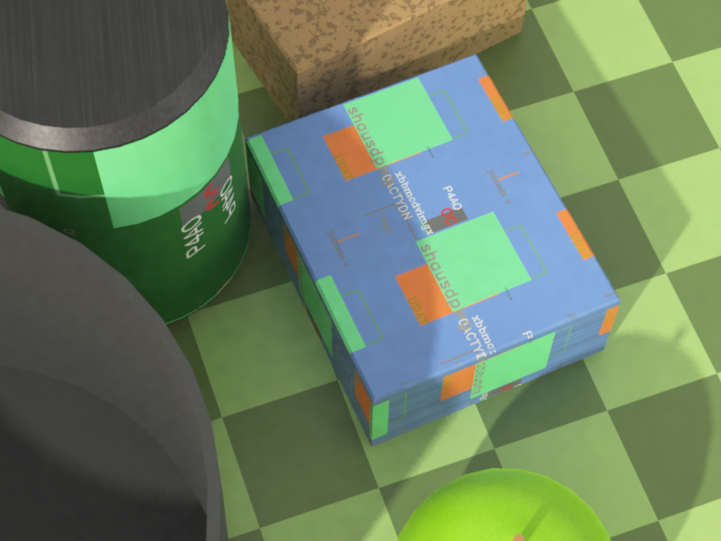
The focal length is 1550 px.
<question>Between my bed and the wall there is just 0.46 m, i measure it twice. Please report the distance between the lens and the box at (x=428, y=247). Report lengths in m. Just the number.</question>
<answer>0.45</answer>
